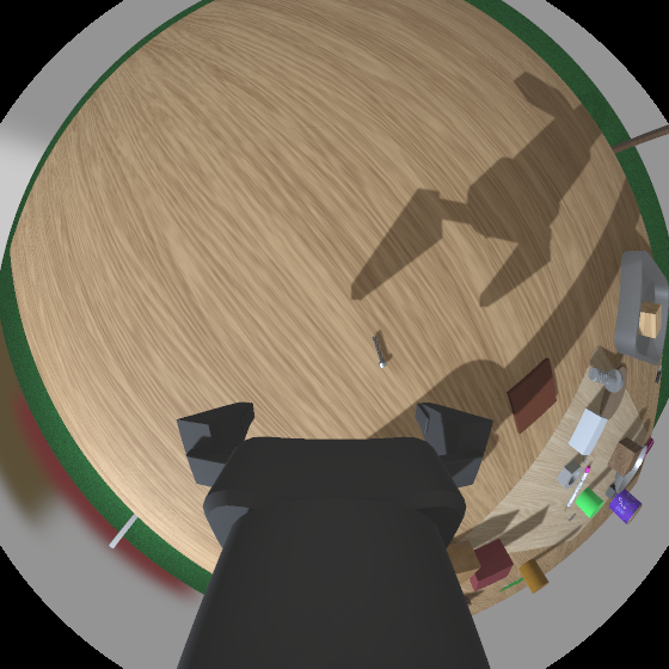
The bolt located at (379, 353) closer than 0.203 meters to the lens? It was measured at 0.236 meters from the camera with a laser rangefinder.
no
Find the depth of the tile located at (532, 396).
0.242 meters
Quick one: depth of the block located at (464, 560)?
0.256 meters
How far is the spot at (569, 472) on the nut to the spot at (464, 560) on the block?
0.255 meters
